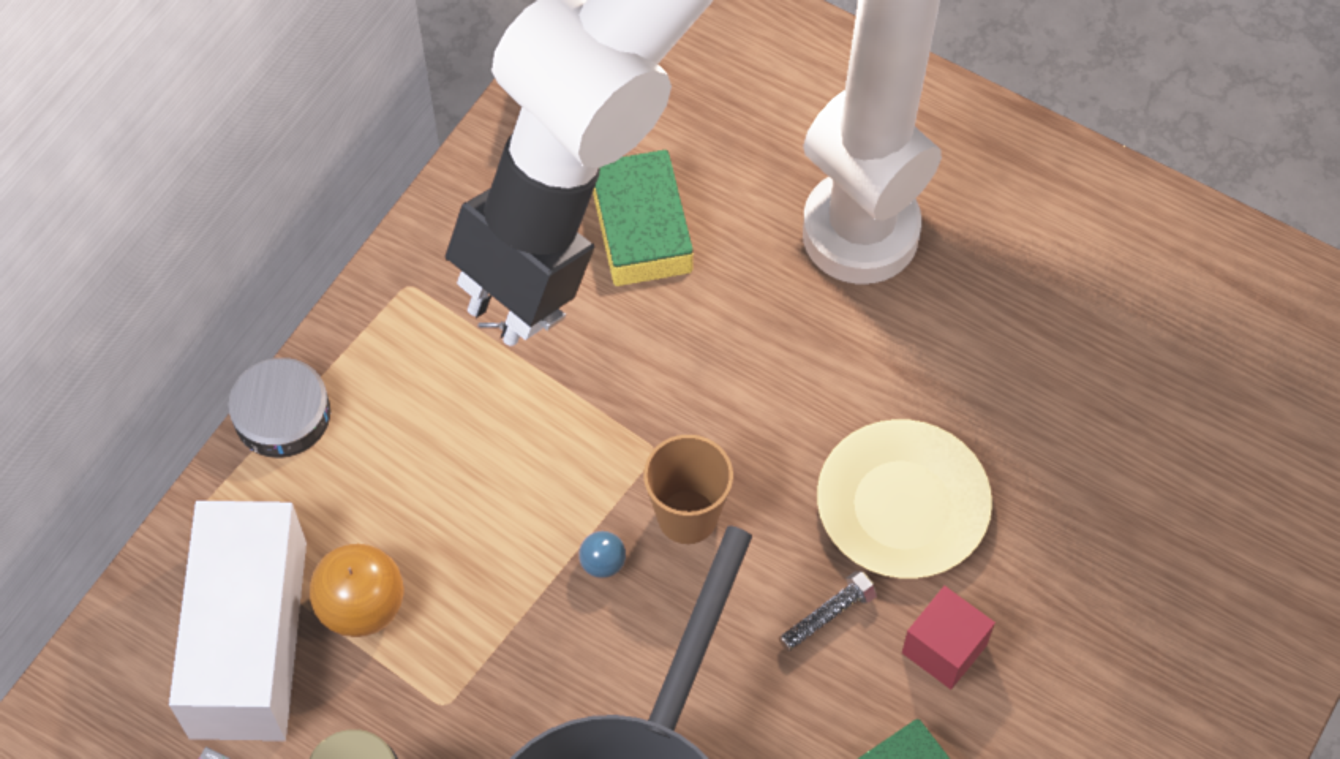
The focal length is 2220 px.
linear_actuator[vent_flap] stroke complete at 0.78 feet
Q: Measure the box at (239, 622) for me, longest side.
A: 0.6 feet
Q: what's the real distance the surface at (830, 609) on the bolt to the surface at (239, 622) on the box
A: 1.6 feet
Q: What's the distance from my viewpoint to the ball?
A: 6.1 feet
